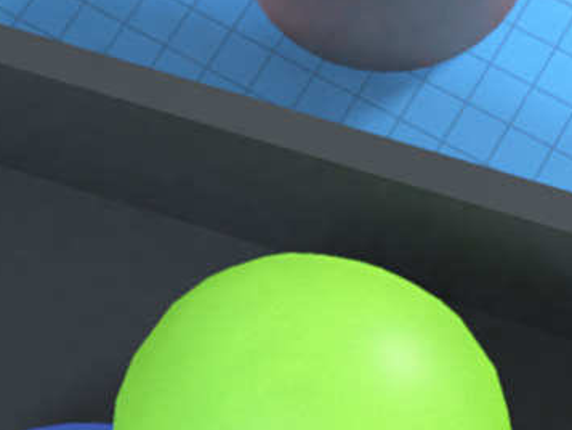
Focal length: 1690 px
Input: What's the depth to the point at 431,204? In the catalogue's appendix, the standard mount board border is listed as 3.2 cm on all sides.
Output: 35.6 cm
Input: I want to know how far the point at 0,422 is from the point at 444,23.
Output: 14.6 cm
